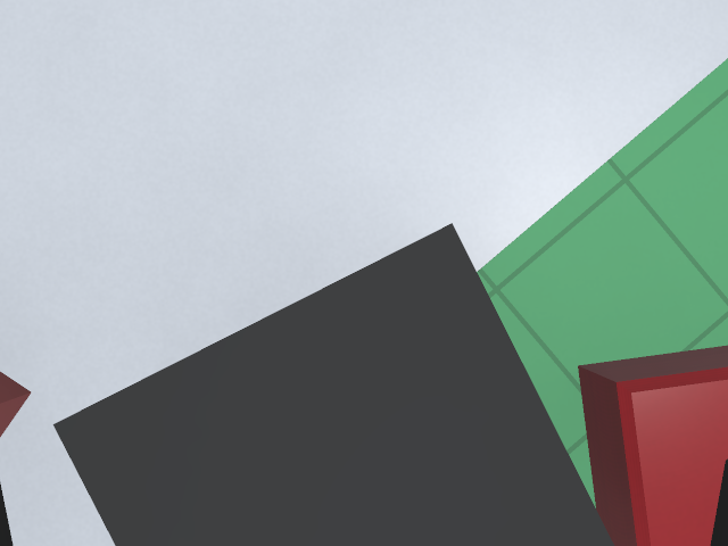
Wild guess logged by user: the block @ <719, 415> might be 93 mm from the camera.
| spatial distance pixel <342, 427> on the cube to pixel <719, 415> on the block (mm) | 55 |
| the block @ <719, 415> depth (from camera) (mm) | 116 |
